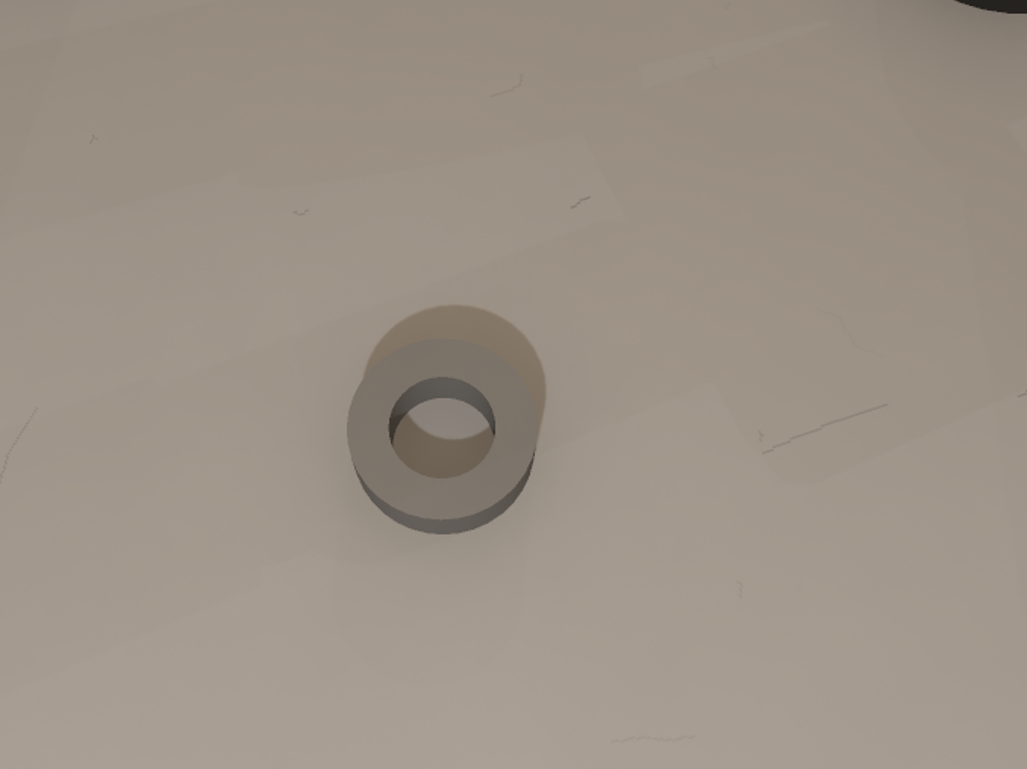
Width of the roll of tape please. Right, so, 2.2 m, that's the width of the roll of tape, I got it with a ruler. About 2.2in, going by the photo. Is 2.2 m a typo?
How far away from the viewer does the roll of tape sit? 14.9in
